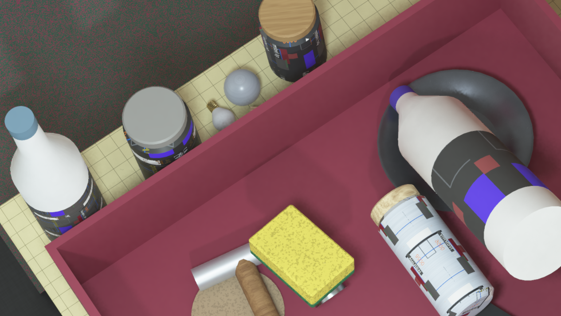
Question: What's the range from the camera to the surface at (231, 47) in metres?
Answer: around 2.77 metres

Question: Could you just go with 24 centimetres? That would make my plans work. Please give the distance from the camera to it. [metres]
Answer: around 2.77 metres

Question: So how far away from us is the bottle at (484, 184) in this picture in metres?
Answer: around 2.01 metres

